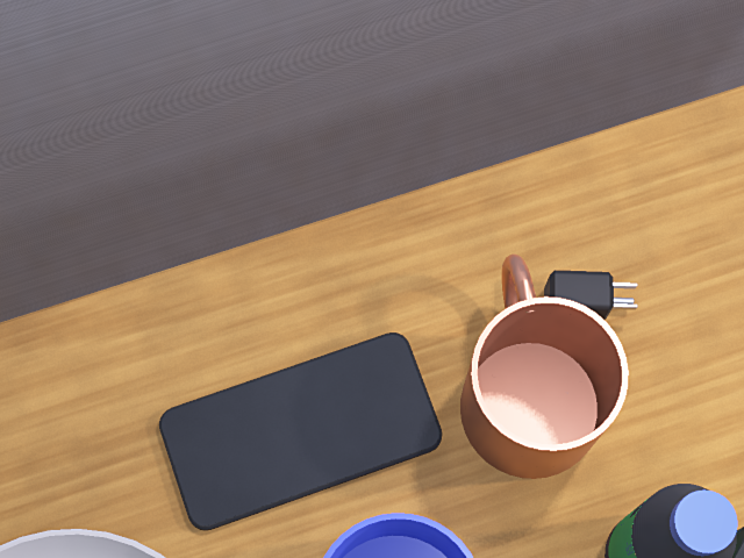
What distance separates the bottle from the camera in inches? about 29.8 in
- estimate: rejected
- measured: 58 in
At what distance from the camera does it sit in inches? 58 in
